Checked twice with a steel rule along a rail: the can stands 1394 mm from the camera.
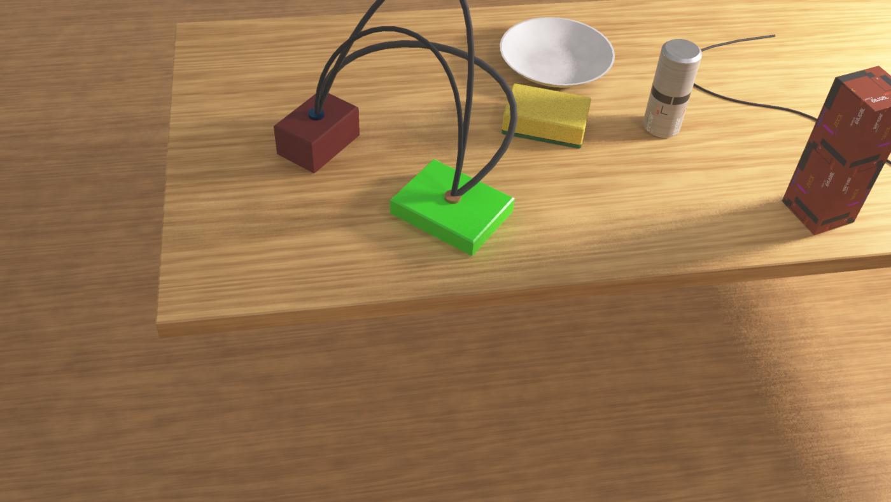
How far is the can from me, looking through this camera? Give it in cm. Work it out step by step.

Distance from the camera = 139.4 cm (from the question)
No estimate is needed, so the answer is 139.4 cm.
